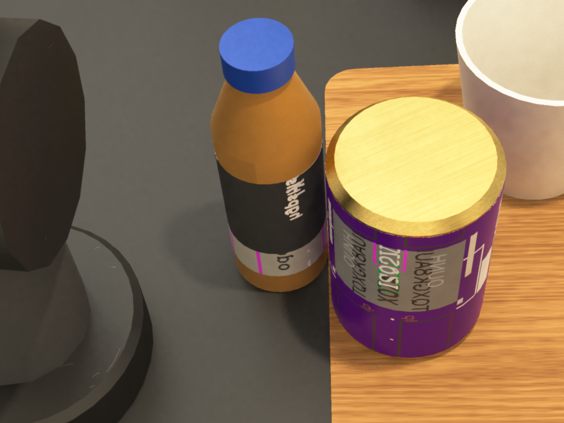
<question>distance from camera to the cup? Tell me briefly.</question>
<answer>It's 53.8 centimetres away.</answer>
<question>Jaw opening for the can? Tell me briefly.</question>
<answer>The can: about 7.1 centimetres.</answer>
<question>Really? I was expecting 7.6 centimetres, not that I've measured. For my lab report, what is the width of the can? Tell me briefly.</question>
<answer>Approximately 7.1 centimetres.</answer>
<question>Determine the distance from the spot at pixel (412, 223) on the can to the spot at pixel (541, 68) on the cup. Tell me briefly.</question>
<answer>Somewhere around 19.1 centimetres.</answer>
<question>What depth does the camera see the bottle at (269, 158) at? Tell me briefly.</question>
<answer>I'd say 42.3 centimetres.</answer>
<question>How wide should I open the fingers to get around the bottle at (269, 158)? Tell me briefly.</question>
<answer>About 4.7 centimetres.</answer>
